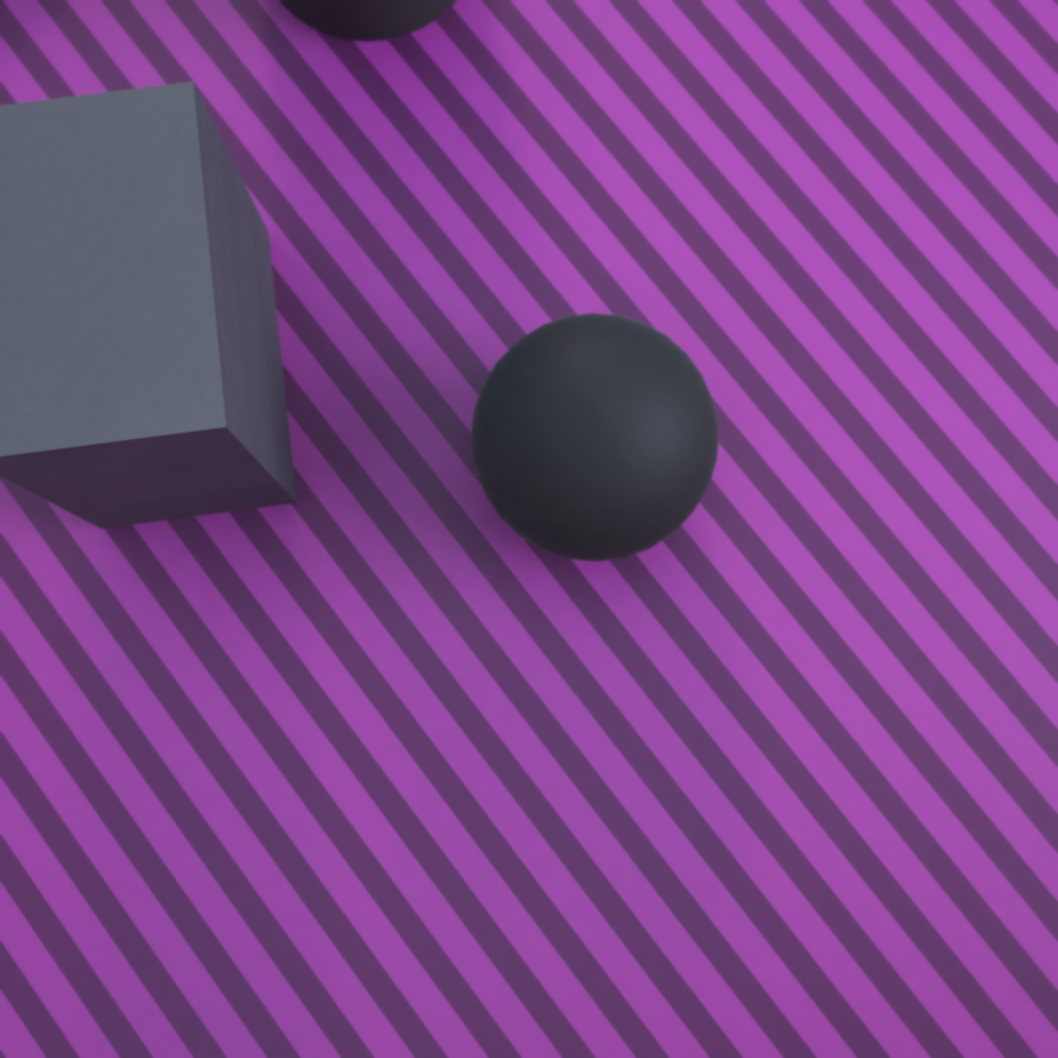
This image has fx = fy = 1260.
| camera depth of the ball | 197 millimeters |
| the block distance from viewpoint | 186 millimeters |
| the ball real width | 41 millimeters |
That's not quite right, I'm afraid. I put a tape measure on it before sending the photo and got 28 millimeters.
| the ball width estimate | 28 millimeters |
